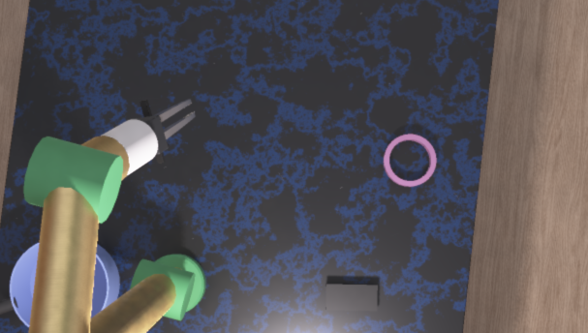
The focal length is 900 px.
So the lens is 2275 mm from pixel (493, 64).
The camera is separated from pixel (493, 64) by 2275 mm.
